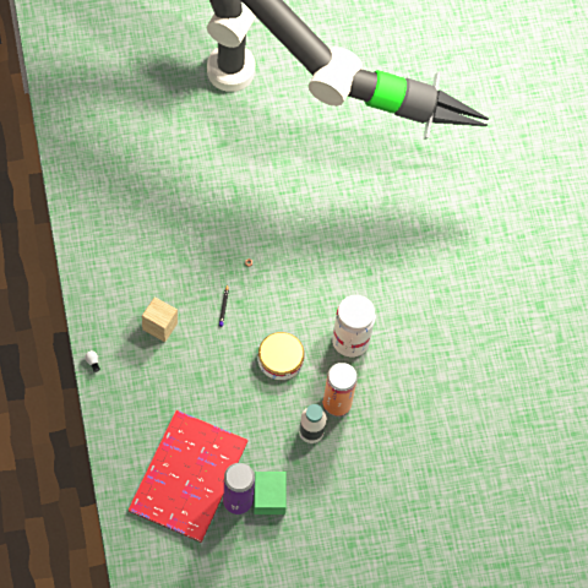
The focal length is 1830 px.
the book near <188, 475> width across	14 centimeters
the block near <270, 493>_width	6 centimeters
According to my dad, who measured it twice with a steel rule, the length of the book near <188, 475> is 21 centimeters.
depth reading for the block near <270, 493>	327 centimeters
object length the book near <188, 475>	21 centimeters
